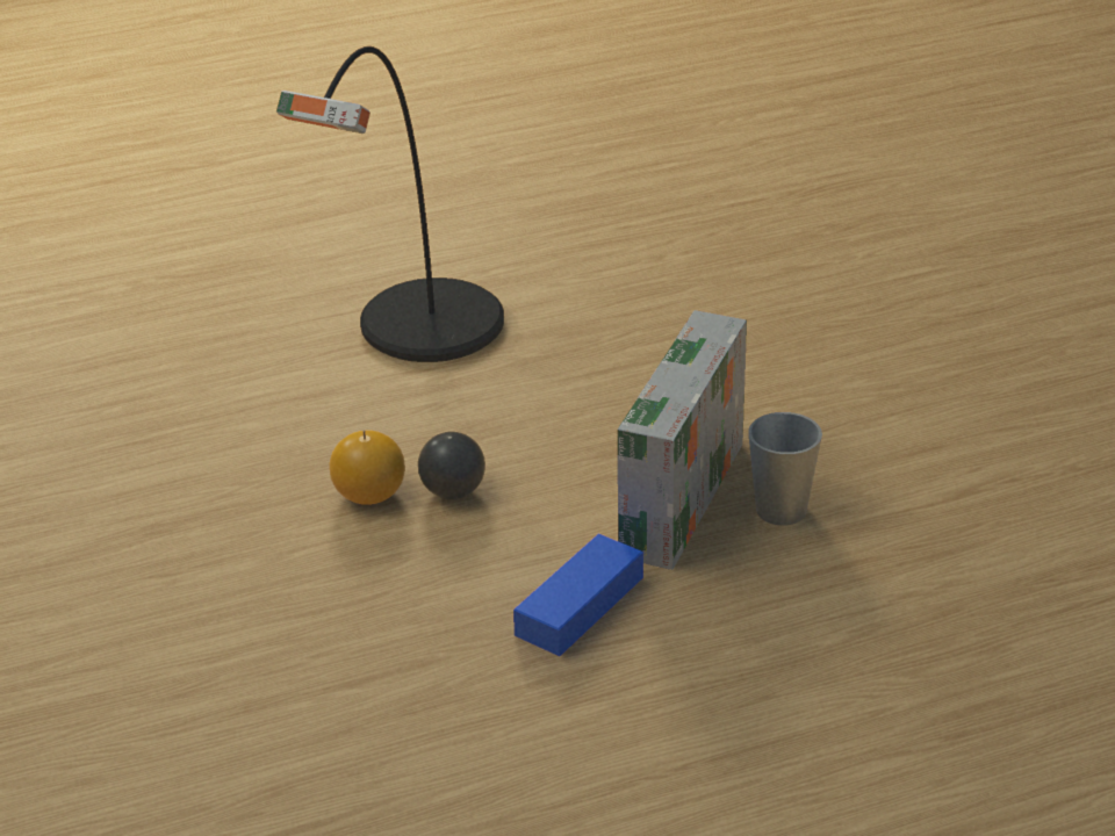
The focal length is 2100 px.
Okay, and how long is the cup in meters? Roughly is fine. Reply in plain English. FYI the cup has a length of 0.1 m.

0.1 m.

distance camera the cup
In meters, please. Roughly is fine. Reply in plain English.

1.8 m from the camera.

